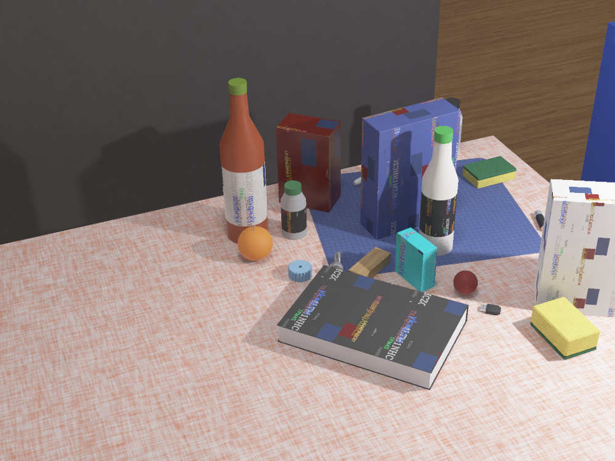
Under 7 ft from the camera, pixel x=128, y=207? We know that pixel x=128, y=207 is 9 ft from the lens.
no
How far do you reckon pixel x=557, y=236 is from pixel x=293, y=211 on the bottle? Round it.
about 2 ft
